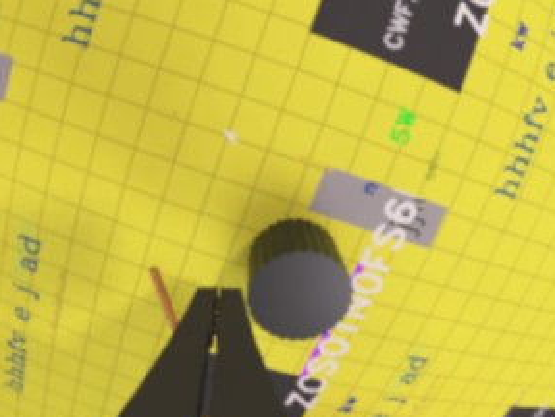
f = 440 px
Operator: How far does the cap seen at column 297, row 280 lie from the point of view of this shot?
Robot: Around 15.7 cm.
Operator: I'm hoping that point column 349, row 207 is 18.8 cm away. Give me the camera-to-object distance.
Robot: Somewhere near 18.3 cm.
